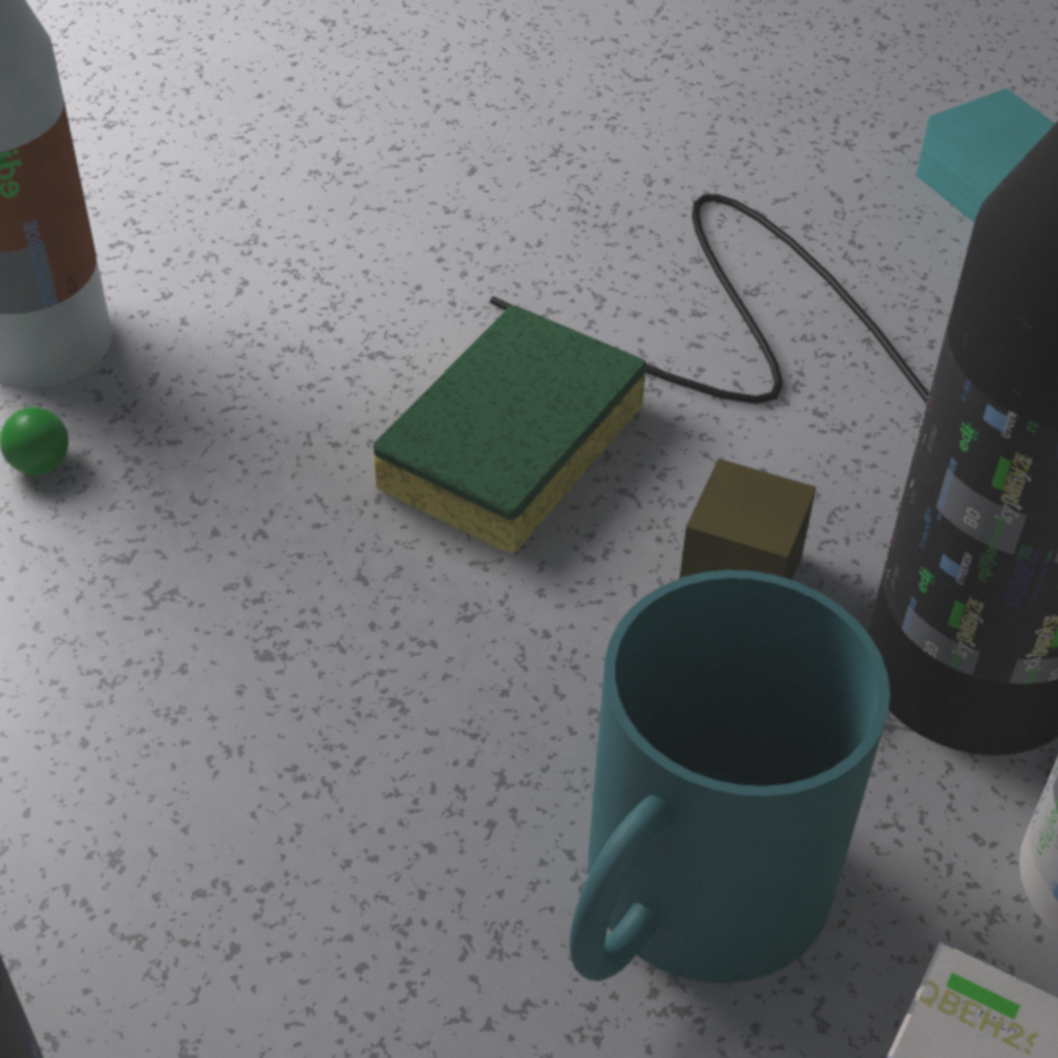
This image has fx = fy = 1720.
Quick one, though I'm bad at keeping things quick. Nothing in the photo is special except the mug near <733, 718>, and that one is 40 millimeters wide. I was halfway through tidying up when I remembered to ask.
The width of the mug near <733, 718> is 40 millimeters.
